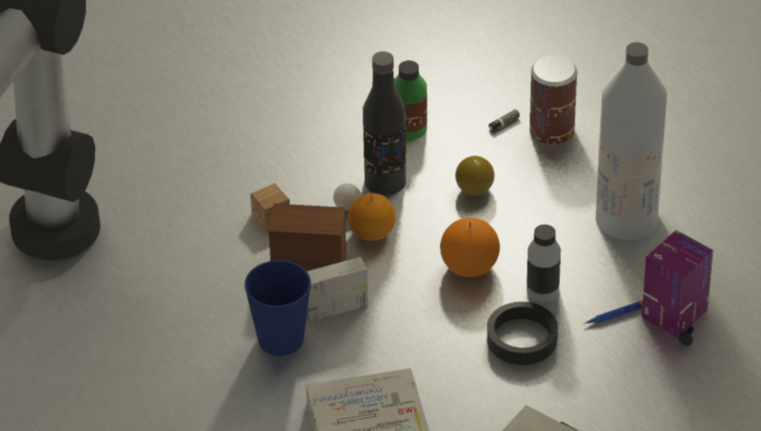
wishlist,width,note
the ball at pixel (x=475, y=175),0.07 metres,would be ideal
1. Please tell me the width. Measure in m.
About 0.05 metres across.
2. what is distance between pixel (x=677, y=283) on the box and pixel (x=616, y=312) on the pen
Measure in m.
approx 0.12 metres
